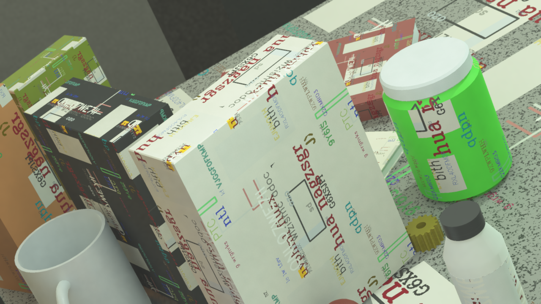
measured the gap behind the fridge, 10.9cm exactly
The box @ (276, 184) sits 101.5cm from the camera.
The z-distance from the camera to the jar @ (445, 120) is 111.2cm.
